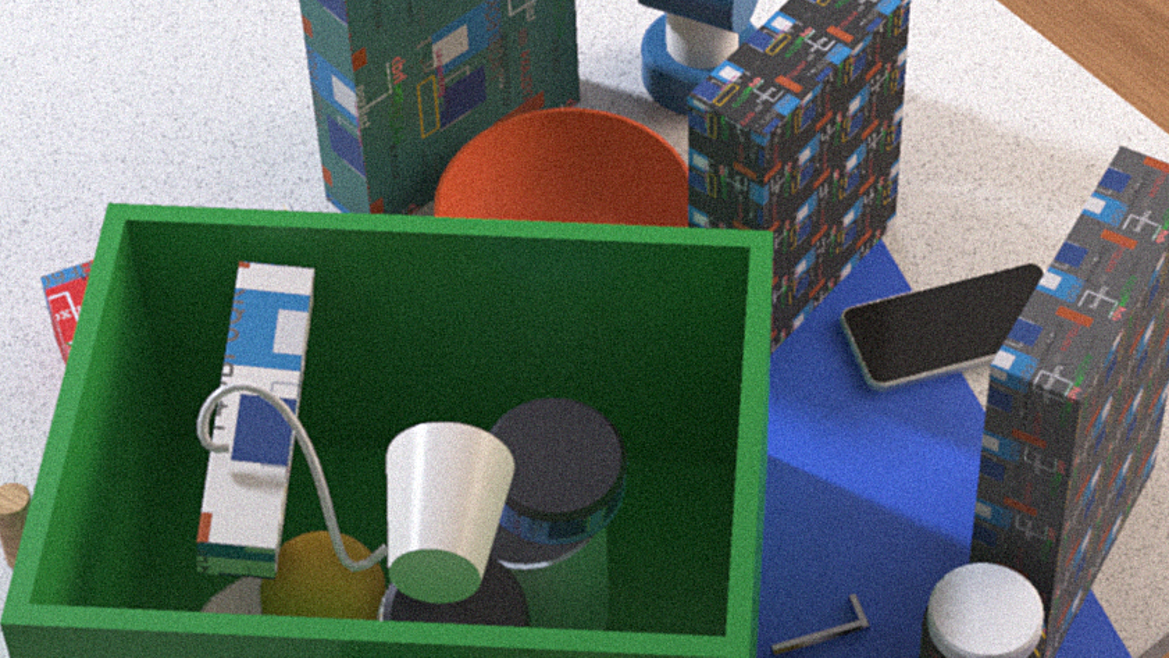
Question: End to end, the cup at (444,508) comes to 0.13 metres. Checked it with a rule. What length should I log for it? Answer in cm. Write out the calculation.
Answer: Physical size = 13.0 cm (your figure)
Answer: 13.0 cm
